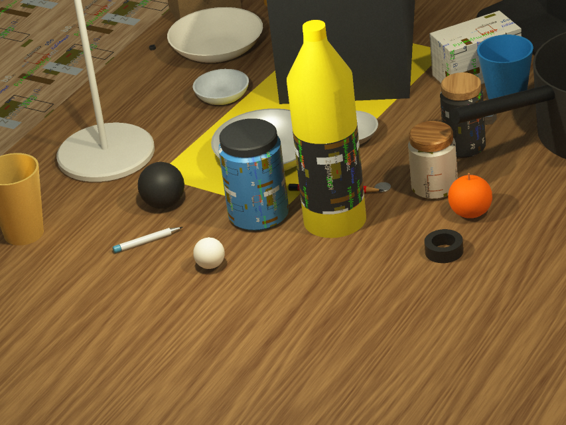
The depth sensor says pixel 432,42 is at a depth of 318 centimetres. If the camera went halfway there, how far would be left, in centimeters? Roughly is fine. 159 centimetres
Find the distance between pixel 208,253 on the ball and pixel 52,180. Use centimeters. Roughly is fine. 38 centimetres
